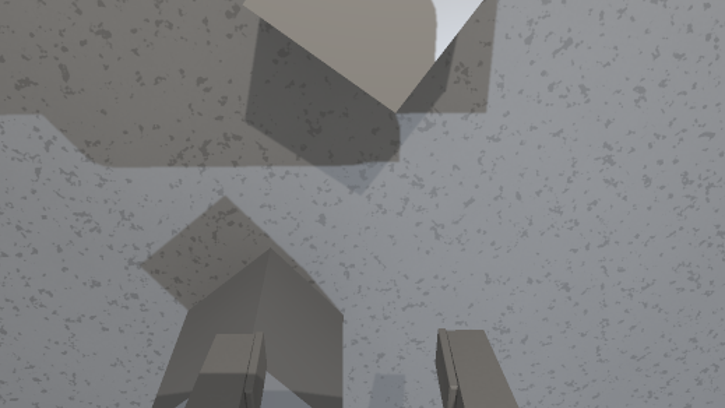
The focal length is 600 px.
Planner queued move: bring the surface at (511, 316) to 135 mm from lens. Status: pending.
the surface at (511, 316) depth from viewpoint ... 168 mm.
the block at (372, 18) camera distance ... 99 mm.
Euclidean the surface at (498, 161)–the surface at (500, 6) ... 36 mm.
